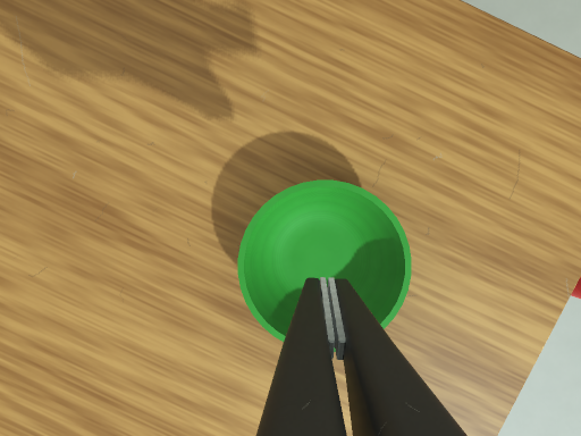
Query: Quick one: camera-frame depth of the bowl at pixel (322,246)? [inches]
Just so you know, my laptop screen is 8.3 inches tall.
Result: 6.9 inches
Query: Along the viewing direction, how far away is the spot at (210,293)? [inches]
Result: 7.2 inches
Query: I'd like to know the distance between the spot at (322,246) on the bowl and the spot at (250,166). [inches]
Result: 2.3 inches
